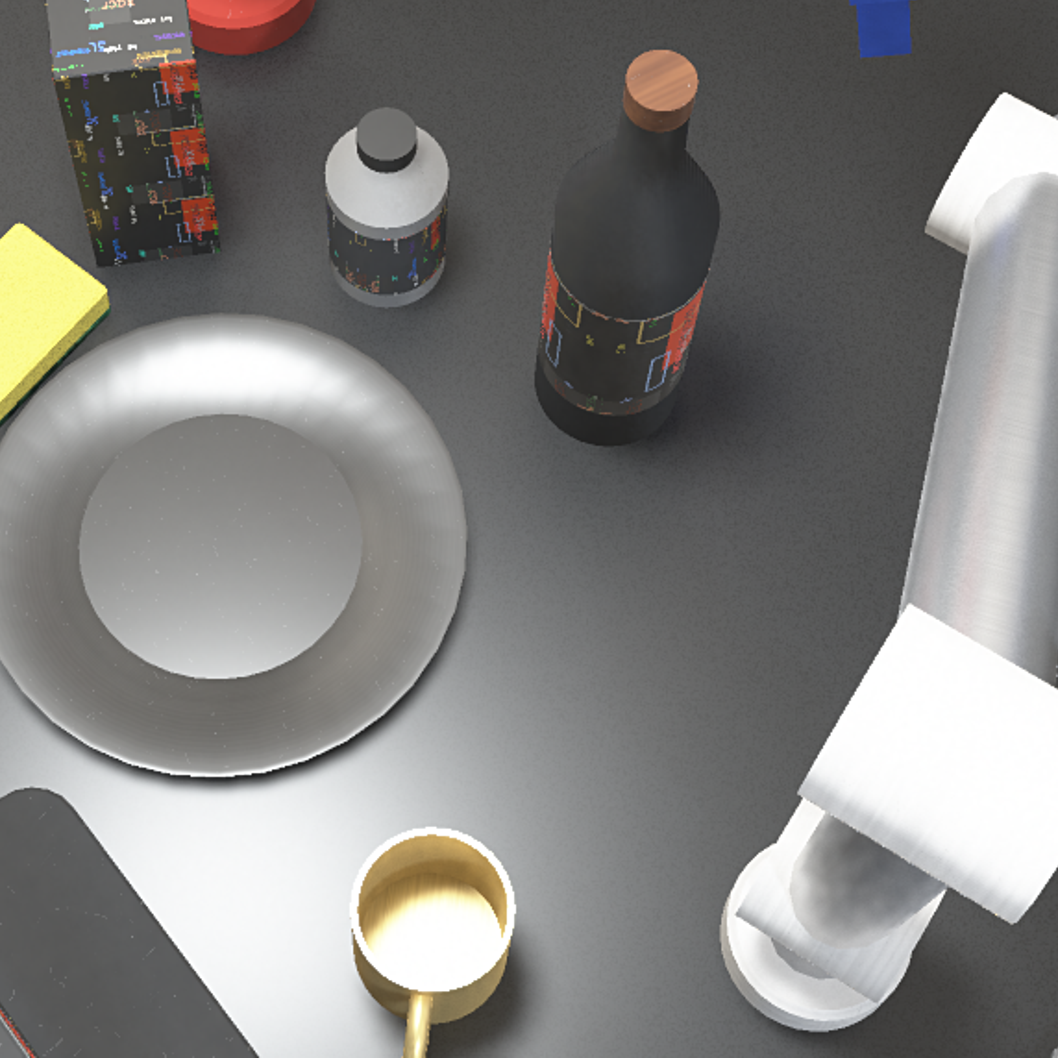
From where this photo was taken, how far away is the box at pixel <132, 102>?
120 centimetres
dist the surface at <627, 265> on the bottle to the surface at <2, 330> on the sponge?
35.6 centimetres
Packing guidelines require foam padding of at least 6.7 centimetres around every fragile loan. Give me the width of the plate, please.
24.9 centimetres
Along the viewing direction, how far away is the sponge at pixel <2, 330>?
130.3 centimetres
